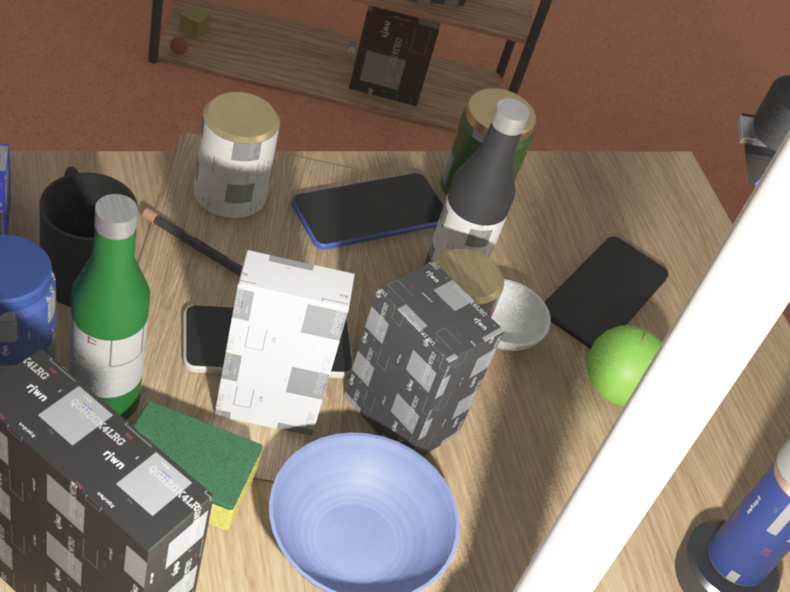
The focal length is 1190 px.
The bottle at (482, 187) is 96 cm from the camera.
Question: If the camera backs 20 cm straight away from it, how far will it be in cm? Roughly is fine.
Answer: 116 cm

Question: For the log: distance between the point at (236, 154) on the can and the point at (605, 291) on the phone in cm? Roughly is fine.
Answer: 36 cm

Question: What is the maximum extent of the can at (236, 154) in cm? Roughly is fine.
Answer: 11 cm

